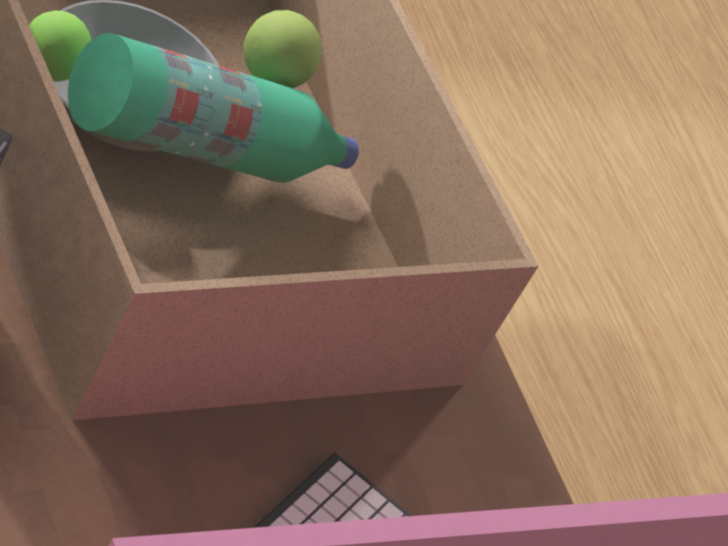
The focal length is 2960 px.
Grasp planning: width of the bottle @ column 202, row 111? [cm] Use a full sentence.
The bottle @ column 202, row 111 has a width of 9 centimetres.
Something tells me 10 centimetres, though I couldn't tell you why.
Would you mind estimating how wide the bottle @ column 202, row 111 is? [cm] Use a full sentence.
Edge to edge, the bottle @ column 202, row 111 spans 9 centimetres.
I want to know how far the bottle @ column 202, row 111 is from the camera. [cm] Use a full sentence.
The bottle @ column 202, row 111 sits 263 centimetres from the camera.
